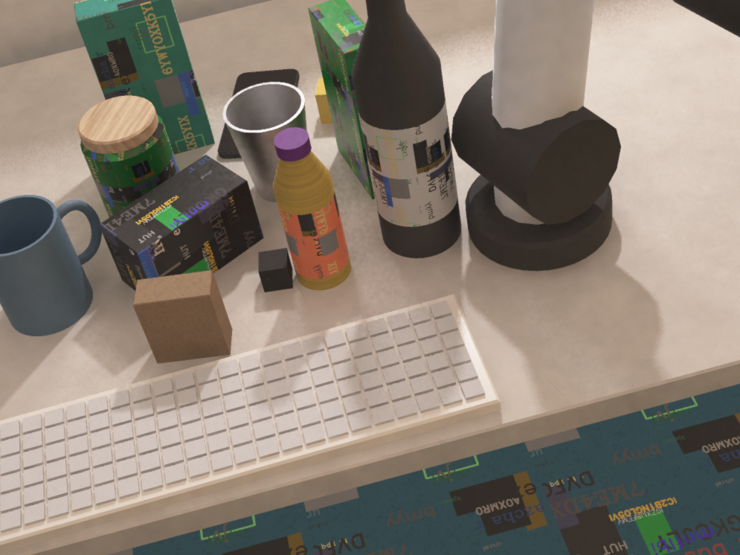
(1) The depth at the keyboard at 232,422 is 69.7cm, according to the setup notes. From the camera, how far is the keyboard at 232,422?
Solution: The depth of the keyboard at 232,422 is 69.7cm.
